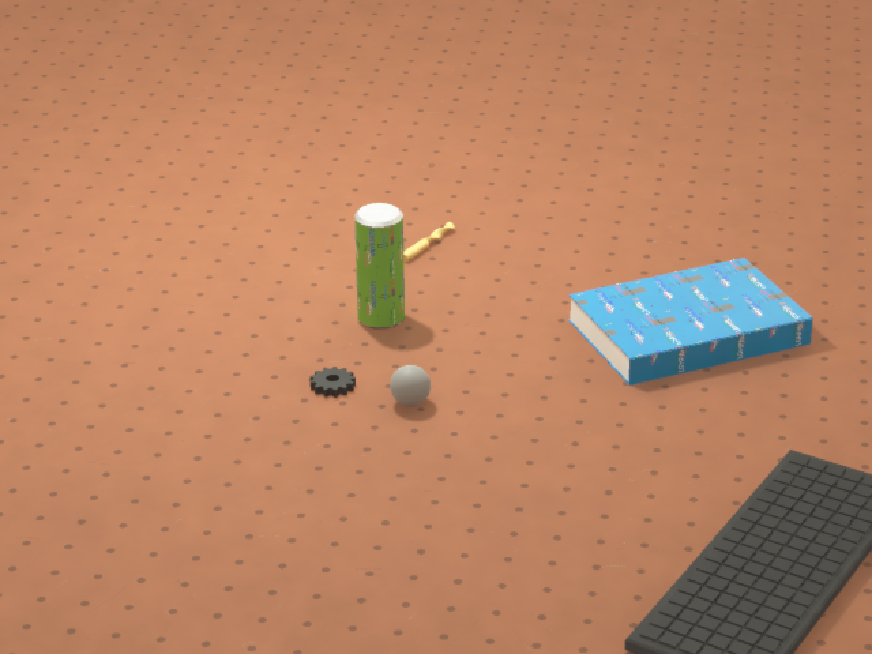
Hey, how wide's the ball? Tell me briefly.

Just about 0.04 m.

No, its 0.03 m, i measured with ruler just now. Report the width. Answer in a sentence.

I'll go with the given 0.03 m.

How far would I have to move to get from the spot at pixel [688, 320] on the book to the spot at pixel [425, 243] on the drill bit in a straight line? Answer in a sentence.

It comes to 0.27 m.

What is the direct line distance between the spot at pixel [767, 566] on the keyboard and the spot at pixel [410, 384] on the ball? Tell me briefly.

0.32 m

